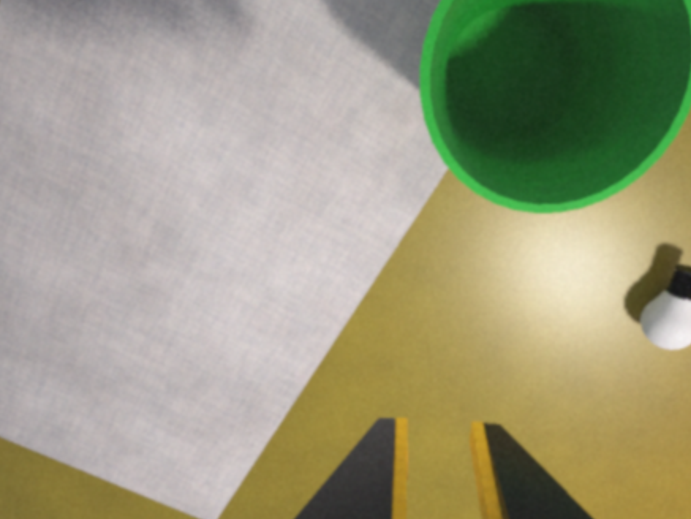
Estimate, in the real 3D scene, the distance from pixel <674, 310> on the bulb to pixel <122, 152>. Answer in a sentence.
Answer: The 3D distance between pixel <674, 310> on the bulb and pixel <122, 152> comes to 0.279 m.
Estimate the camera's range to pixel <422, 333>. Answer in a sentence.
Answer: Pixel <422, 333> has a depth from the camera of 0.267 m.
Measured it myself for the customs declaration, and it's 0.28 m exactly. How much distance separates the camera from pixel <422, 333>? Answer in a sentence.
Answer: Measured from the camera, pixel <422, 333> is 0.28 m away.
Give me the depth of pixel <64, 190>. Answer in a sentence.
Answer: Along the camera's viewing axis, pixel <64, 190> is 0.268 m out.
